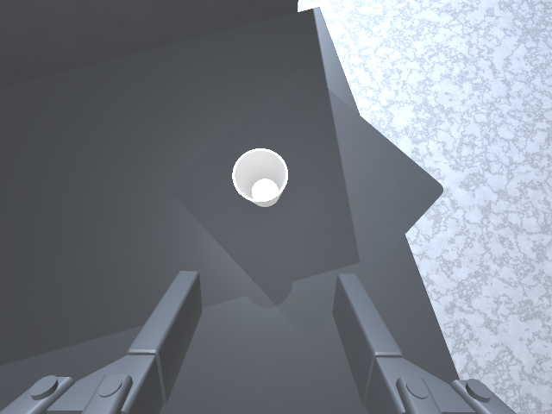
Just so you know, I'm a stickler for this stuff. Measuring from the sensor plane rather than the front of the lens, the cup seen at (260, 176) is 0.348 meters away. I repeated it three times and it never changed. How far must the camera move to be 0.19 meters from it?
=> 0.158 meters.
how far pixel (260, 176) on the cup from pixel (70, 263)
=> 0.309 meters.
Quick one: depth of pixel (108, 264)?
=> 0.345 meters.
